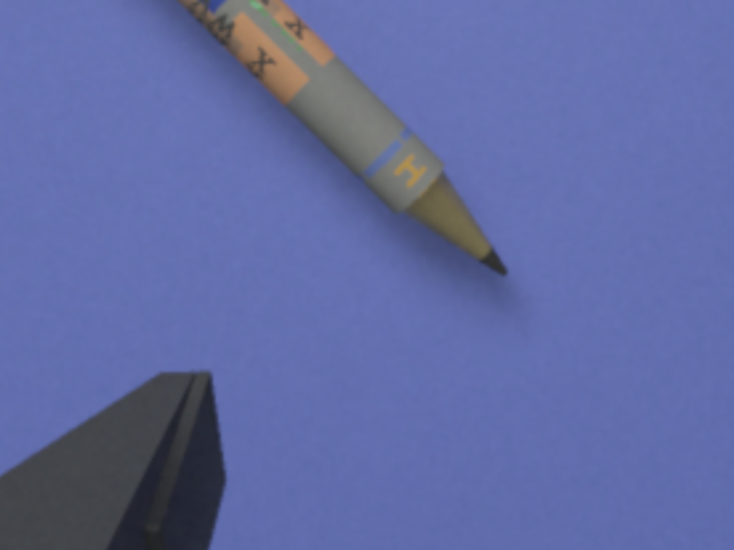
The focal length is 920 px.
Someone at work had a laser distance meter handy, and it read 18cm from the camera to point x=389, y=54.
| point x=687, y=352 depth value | 19.5cm |
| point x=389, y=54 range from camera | 18cm |
